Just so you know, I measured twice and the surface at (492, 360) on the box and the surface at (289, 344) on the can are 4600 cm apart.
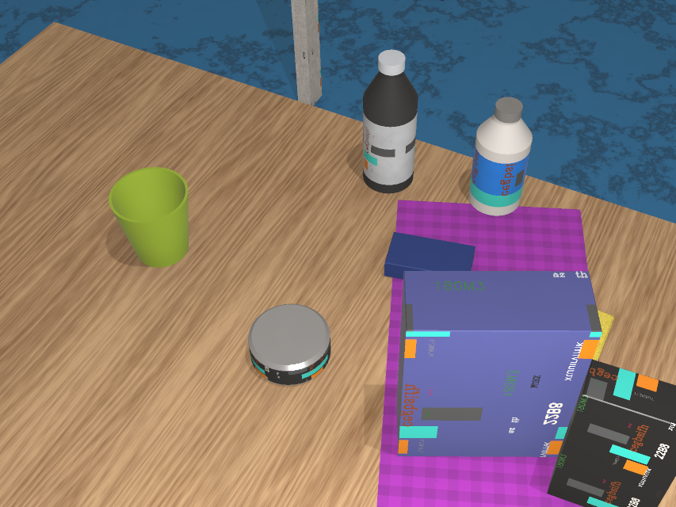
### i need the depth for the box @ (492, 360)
71.1 cm

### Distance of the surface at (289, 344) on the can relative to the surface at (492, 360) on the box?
I think there's been a mix-up: it looks like 24.9 cm, not 4600 cm.

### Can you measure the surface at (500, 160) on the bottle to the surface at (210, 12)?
217.6 cm

